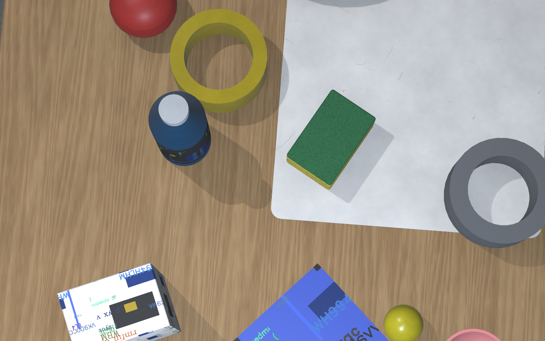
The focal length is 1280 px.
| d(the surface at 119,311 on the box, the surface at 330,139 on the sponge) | 1 foot. |
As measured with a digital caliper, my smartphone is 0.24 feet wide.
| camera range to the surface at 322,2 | 4.8 feet. |
